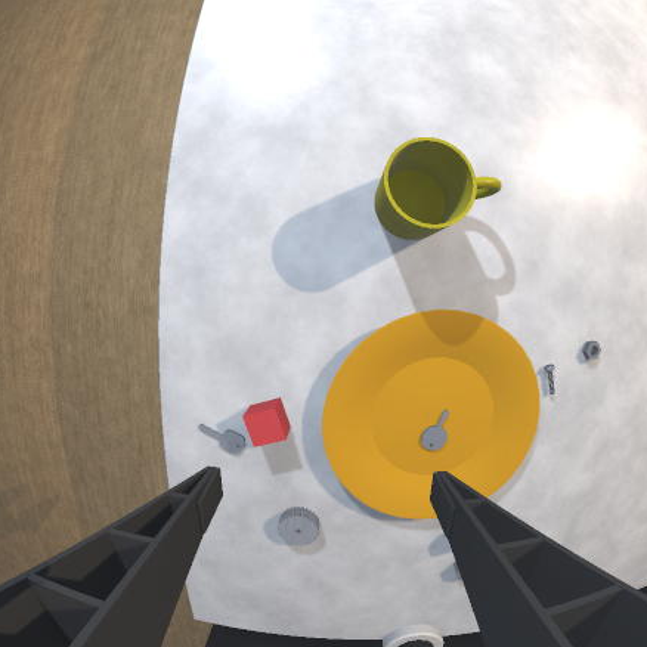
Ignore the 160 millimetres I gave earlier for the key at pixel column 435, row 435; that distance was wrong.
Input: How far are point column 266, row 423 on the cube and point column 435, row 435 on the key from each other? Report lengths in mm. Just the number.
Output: 171
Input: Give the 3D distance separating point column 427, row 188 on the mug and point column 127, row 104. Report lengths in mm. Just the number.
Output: 1216
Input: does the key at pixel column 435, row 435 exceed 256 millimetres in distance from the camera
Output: Yep
